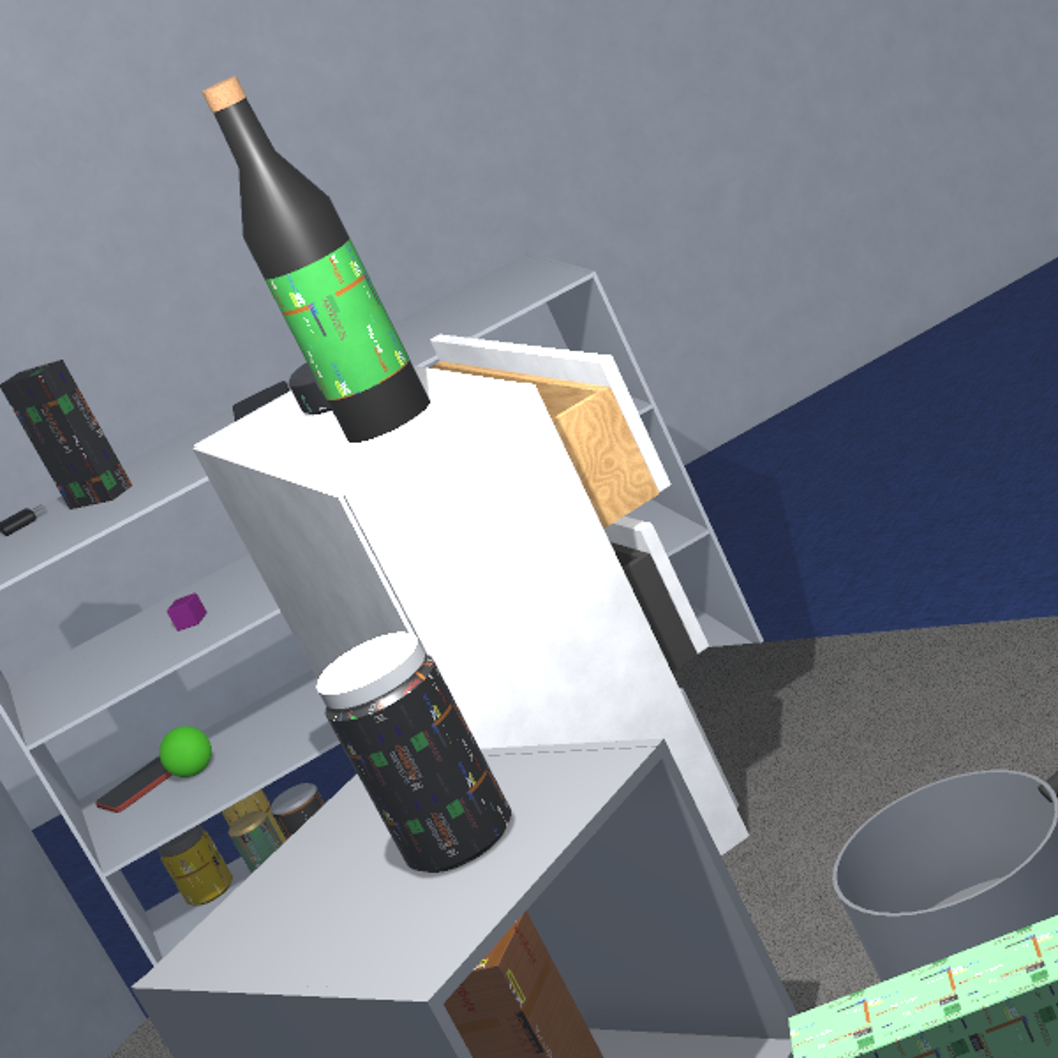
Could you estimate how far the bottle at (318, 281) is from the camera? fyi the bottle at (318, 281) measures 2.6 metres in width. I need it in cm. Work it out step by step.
2.6 metres can't be right, so I'll go by the picture.
Physical size ~ 7.4 cm
Edges: (265, 276), (348, 235)
Size in the image = sqrt((348 - 265)**2 + (276 - 235)**2) = 93 px
Focal length ~ 2180 px
Distance from the camera = focal length * physical size / size in the image = 2180 * 7.4 / 93 = 173.5 cm
